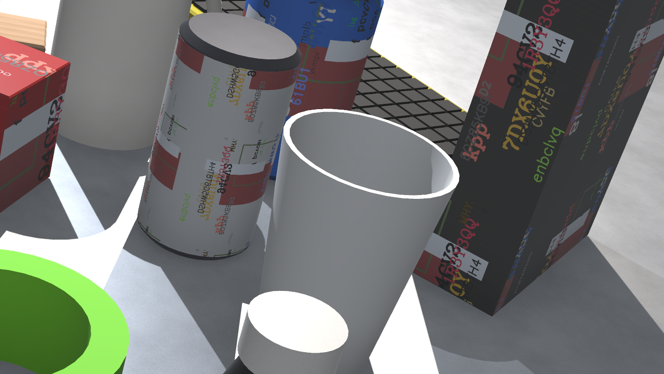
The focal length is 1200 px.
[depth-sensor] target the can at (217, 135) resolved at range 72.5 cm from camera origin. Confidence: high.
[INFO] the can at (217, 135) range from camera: 72.5 cm.
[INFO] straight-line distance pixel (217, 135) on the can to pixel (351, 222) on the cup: 13.3 cm.
